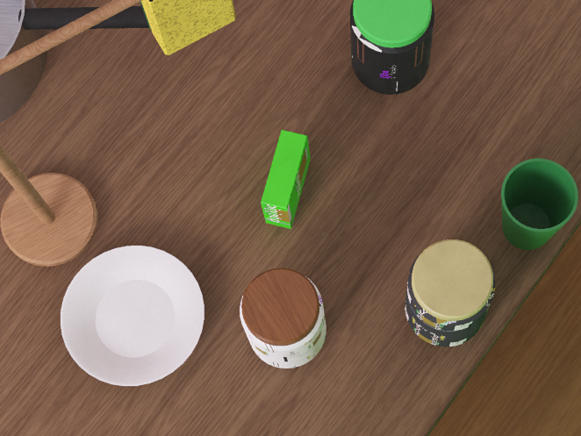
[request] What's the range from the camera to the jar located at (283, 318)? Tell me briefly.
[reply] The depth is 128.7 cm.
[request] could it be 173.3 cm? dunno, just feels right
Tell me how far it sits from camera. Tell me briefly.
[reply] About 128.7 cm.
